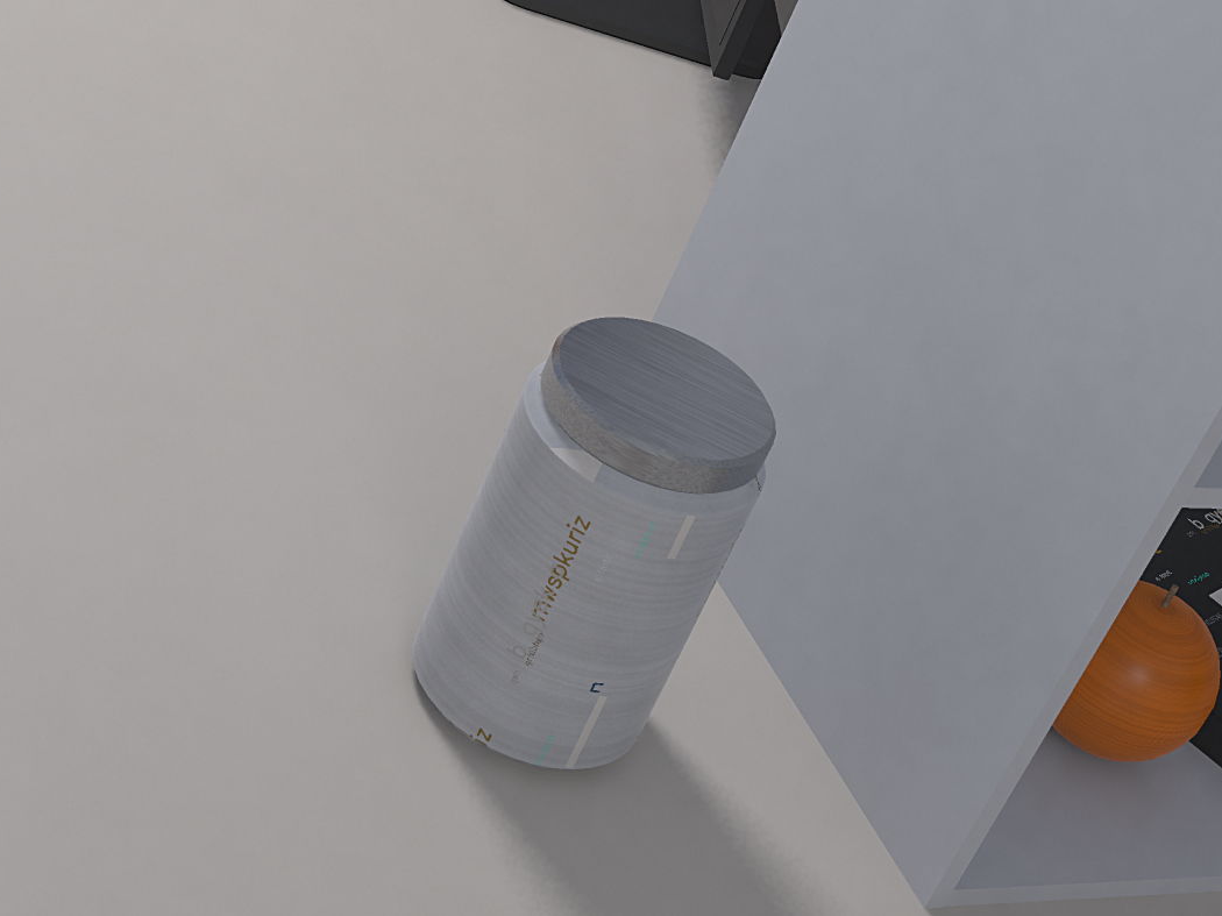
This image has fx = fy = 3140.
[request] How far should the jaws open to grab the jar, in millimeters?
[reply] 87
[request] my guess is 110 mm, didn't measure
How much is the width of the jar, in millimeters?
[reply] 87
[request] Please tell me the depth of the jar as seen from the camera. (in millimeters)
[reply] 1058
